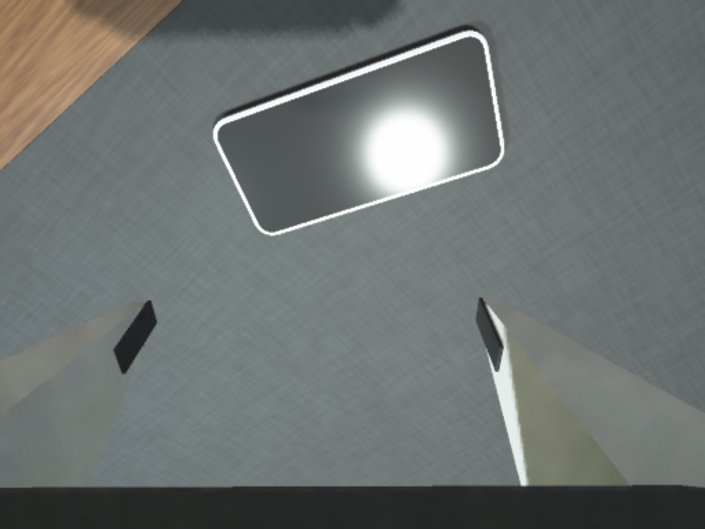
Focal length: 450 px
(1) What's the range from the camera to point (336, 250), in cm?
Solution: 27.6 cm
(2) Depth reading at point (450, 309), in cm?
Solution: 30 cm
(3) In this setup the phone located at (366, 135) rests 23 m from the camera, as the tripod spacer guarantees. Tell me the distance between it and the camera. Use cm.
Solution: That 23 m doesn't fit this picture. I'd estimate 23.3 cm.
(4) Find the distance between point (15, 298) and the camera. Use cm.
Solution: 29.2 cm
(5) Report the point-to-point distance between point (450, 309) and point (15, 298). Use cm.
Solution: 28.4 cm
